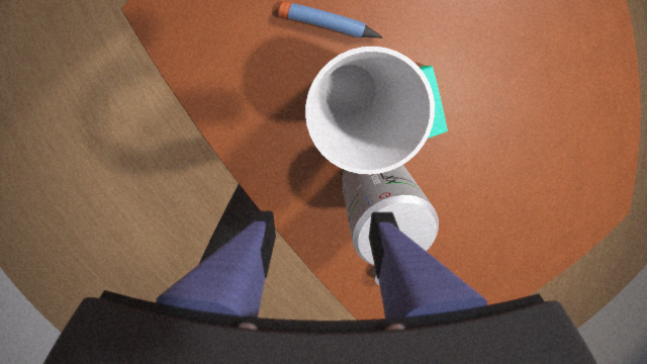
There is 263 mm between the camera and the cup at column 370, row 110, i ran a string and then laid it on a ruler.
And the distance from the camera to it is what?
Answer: 263 mm.
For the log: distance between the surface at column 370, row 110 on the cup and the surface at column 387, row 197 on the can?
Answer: Approximately 103 mm.
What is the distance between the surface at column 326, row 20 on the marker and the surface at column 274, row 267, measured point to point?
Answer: Approximately 1373 mm.
